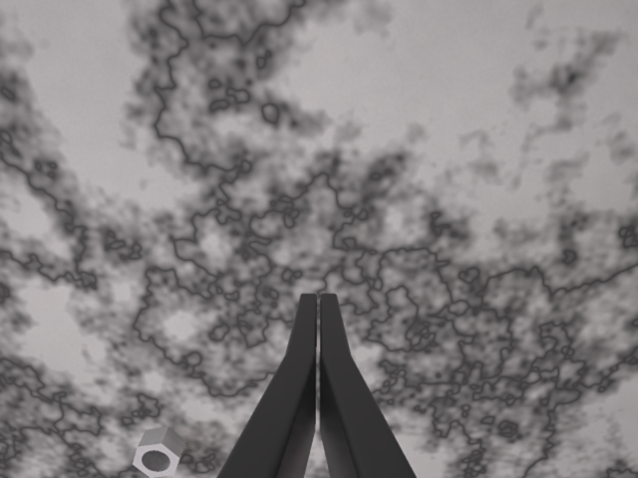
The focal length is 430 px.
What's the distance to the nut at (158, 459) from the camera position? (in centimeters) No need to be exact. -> ~17 cm
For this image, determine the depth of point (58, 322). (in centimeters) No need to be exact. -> ~15 cm
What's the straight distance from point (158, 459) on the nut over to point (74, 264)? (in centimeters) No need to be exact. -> ~8 cm
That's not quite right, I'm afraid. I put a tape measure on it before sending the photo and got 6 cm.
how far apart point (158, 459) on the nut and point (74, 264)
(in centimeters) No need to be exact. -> 6 cm
